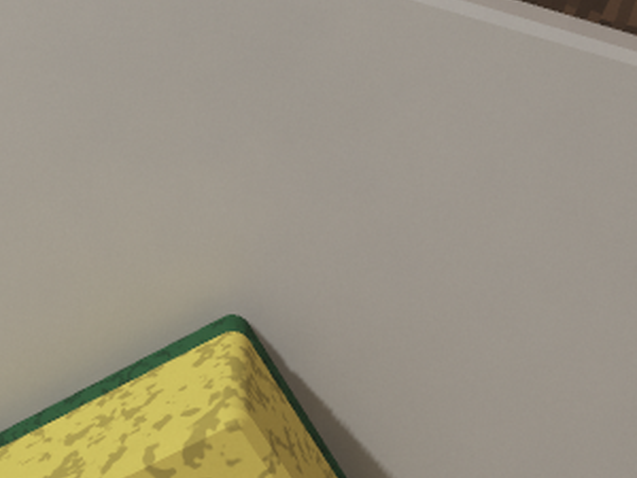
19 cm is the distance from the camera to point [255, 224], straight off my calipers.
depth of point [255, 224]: 19 cm
